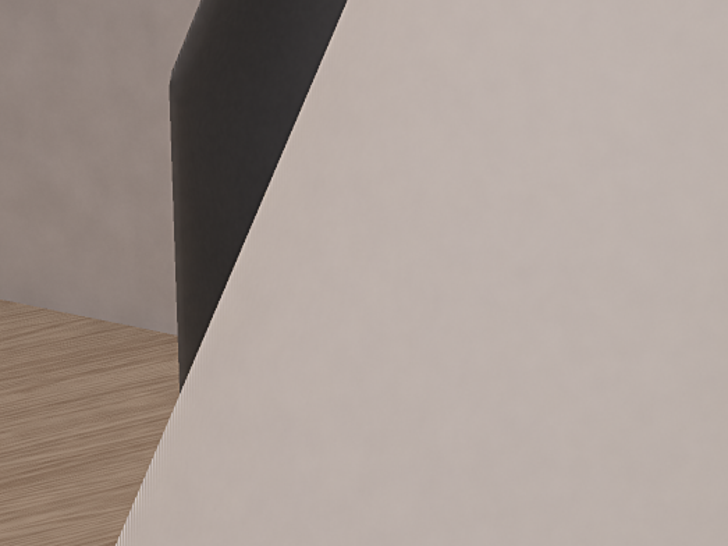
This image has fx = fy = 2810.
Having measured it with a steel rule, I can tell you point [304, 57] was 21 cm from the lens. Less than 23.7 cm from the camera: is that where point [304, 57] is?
Yes.

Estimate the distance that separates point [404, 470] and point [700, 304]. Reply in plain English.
Going straight from point [404, 470] to point [700, 304] covers 1.4 cm.

